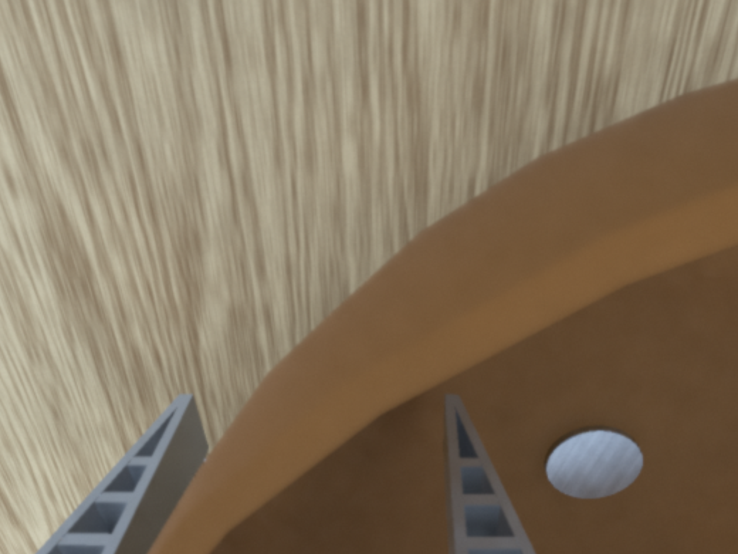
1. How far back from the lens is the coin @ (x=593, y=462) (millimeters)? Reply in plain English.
Roughly 129 millimetres from the viewpoint.
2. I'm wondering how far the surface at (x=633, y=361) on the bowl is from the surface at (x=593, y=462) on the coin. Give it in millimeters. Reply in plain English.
I'd say 29 millimetres.
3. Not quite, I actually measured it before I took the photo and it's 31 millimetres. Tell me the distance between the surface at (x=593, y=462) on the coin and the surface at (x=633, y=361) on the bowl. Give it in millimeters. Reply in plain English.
It comes to 31 millimetres.
